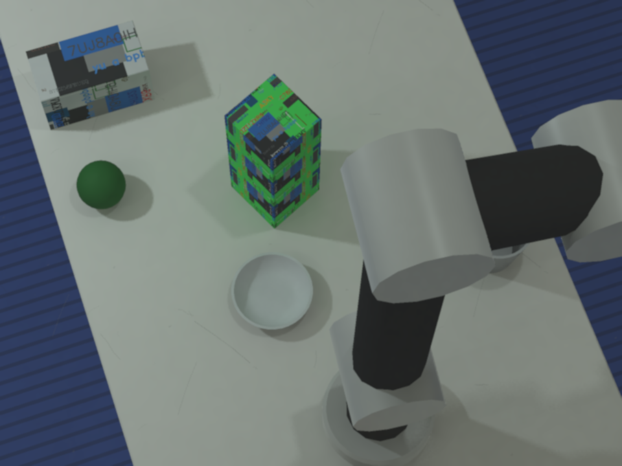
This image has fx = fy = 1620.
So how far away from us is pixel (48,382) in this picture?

2.433 meters

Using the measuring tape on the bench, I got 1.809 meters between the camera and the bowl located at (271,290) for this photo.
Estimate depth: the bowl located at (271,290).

1.809 meters

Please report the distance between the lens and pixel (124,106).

1.885 meters

